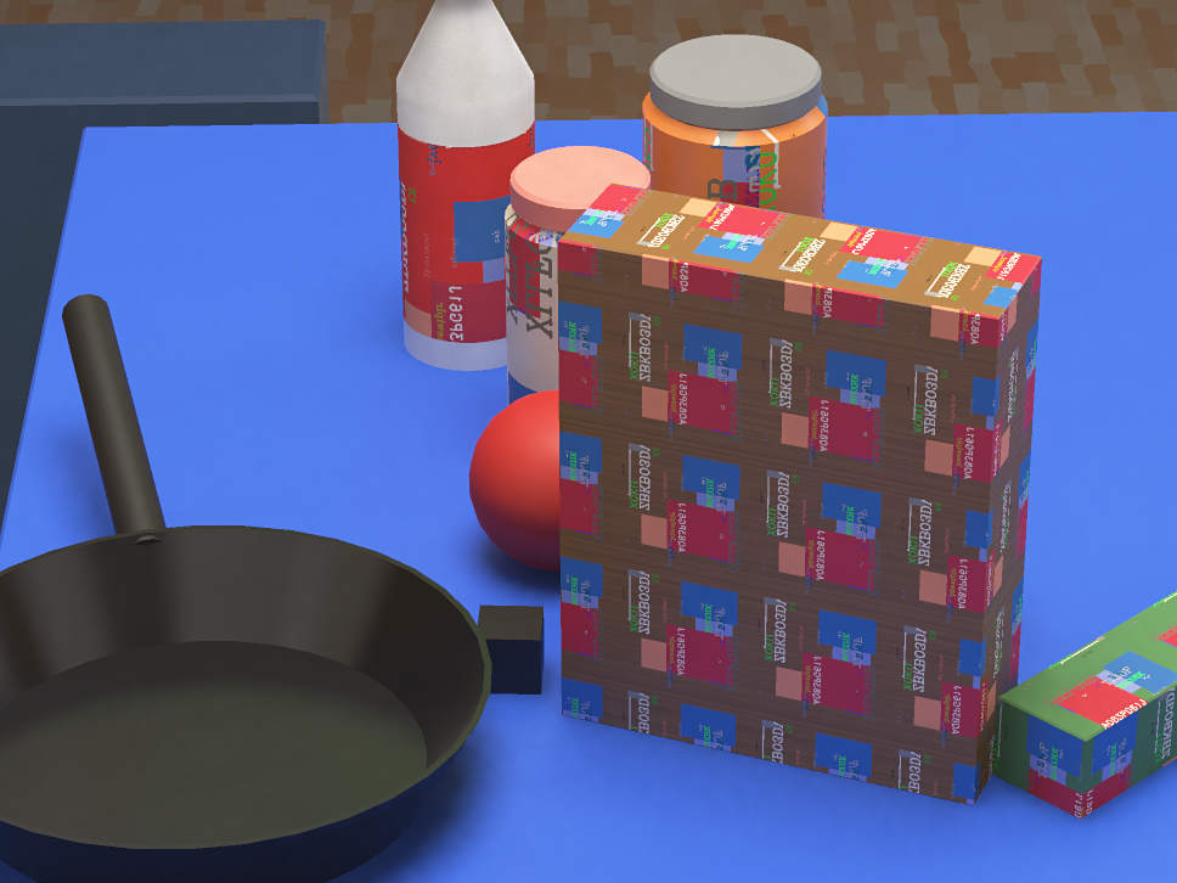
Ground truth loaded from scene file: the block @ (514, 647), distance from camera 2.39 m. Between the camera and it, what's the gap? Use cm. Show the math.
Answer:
Distance from the camera ≈ 239.0 cm (from the question)
There's nothing to calculate: the depth is 239.0 cm.
